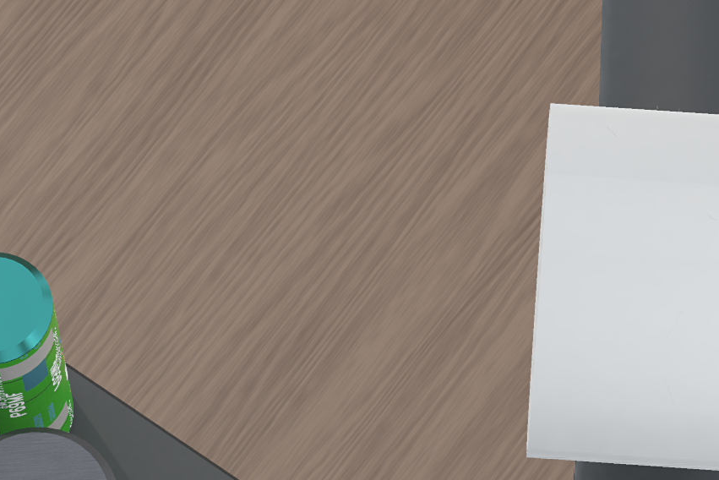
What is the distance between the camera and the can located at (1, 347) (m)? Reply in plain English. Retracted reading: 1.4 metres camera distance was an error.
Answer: The can located at (1, 347) is at a depth of 1.73 metres.
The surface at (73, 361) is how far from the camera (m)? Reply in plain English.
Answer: In camera coordinates, the surface at (73, 361) has a depth of 2.6 metres.
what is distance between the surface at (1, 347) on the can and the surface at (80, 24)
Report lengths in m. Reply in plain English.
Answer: Going straight from the surface at (1, 347) on the can to the surface at (80, 24) covers 0.98 metres.
